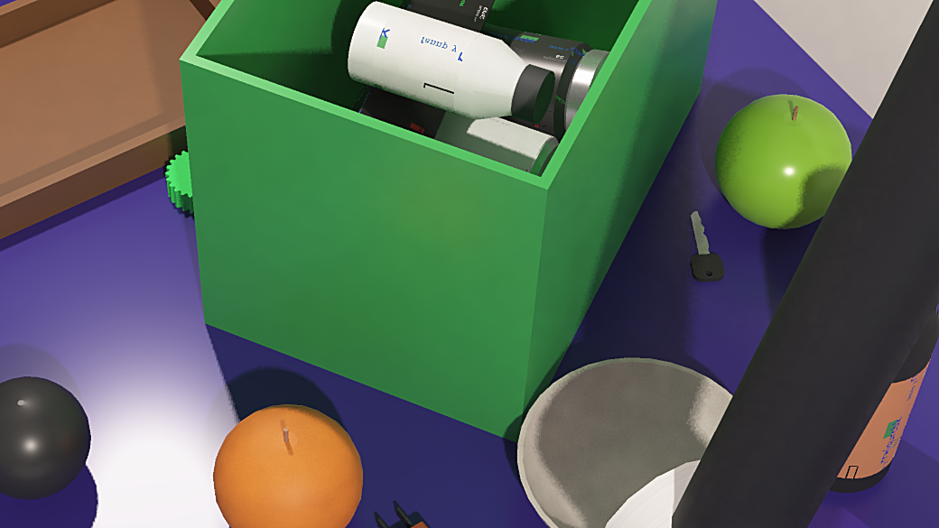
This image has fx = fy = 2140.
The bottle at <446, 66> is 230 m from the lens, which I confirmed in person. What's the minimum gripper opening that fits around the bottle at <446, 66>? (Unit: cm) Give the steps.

230 m can't be right, so I'll go by the picture.
Depth ≈ 116.8 cm
Opposite edges: (439, 107), (464, 28)
Apparent size = sqrt((464 - 439)^2 + (107 - 28)^2) = 83 px
Actual size = depth * apparent size / focal length = 116.8 * 83 / 2140 = 4.5 cm
